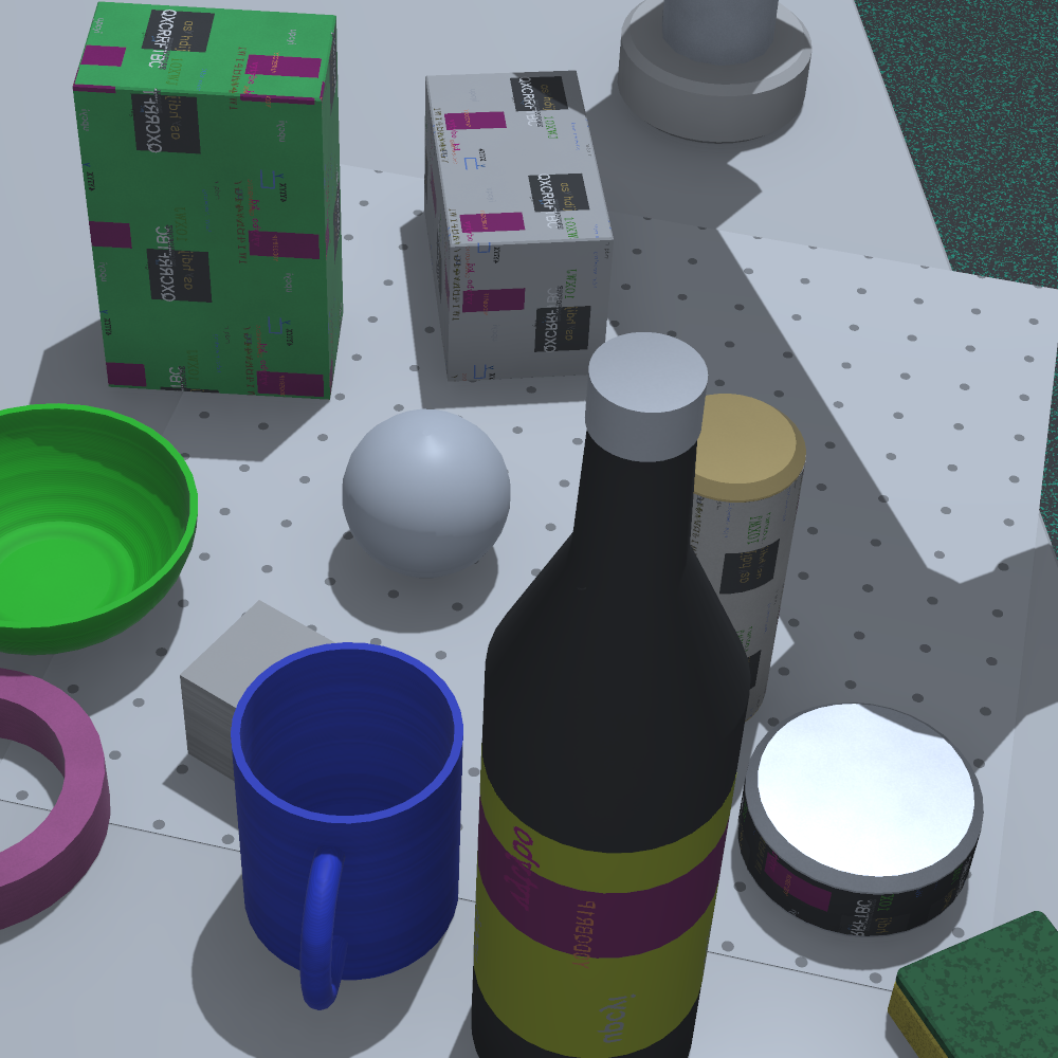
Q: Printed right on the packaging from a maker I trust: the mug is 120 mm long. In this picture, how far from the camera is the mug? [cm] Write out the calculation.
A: True size ≈ 12.0 cm, as given
Opposite edges: (339, 642), (367, 978)
Size in pixels = √((367 − 339)² + (978 − 642)²) = 337 px
Focal length ≈ 2370 px
Depth = focal length × true size / size in pixels = 2370 × 12.0 / 337 = 84.4 cm
